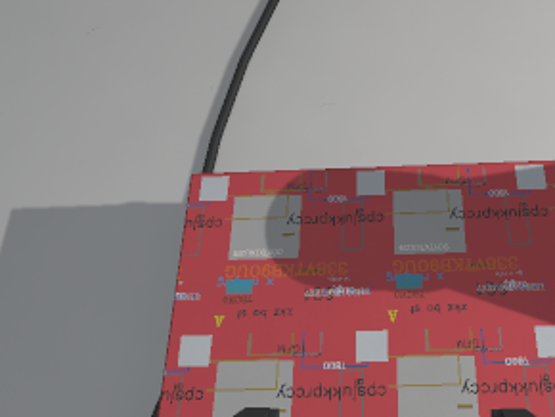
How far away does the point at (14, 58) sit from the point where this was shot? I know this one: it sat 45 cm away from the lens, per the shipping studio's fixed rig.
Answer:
45 cm
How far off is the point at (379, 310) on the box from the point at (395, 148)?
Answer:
around 13.2 cm
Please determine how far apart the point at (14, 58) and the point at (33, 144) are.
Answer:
around 7.1 cm
